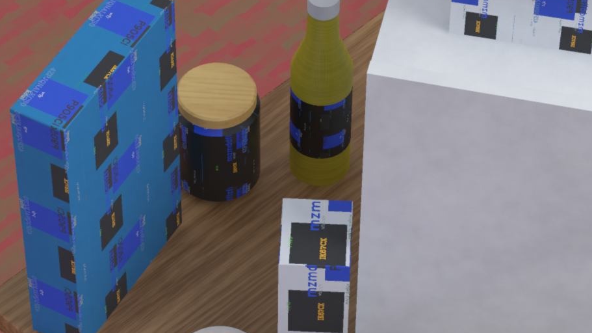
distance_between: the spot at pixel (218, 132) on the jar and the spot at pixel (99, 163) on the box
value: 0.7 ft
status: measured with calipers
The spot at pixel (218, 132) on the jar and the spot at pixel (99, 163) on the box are 0.7 ft apart.
